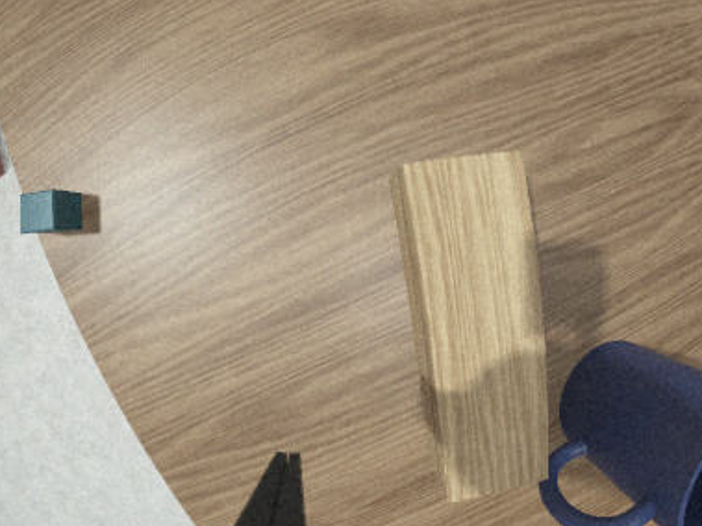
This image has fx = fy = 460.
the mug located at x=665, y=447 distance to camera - 0.138 m
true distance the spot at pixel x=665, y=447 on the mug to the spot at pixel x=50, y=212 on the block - 0.291 m
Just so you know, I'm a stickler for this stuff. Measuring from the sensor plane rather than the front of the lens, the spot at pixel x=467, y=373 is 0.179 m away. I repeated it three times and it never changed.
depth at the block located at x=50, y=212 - 0.189 m
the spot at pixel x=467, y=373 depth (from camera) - 0.179 m
